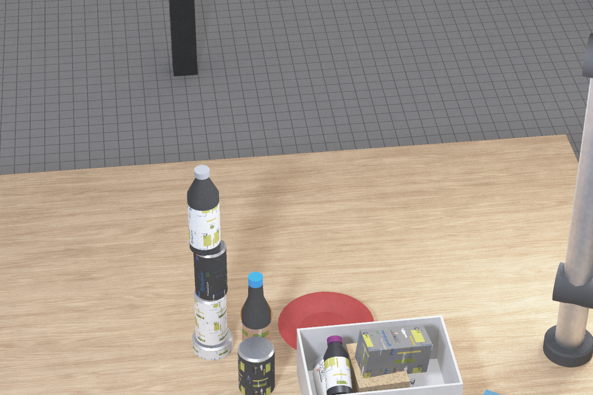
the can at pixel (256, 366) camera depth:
10.4 ft
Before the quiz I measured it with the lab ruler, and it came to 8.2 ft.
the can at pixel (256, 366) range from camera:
8.2 ft
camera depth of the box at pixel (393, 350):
8.1 ft
